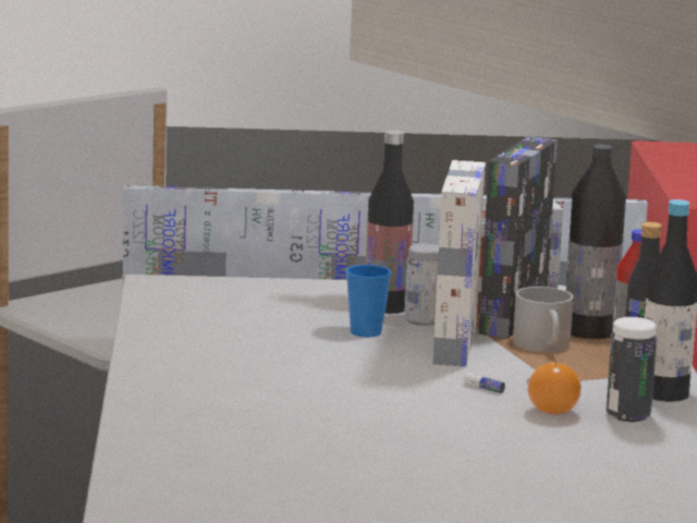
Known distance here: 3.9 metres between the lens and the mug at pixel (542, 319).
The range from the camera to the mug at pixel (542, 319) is 3.9 metres.
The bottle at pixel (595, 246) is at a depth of 3.95 metres.
